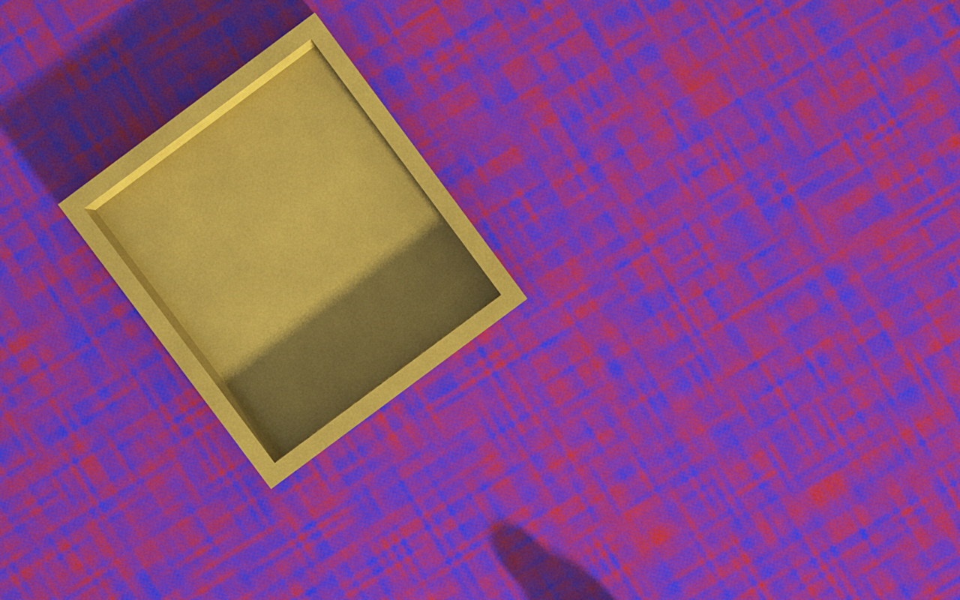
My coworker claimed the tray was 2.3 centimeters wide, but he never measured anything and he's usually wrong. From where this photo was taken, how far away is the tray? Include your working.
True size: about 10.1 cm
Edges: (164, 347), (420, 155)
Apparent size = sqrt((420 - 164)^2 + (347 - 155)^2) = 320 px
Focal length: about 1480 px
Distance = focal length * true size / apparent size = 1480 * 10.1 / 320 = 46.7 cm
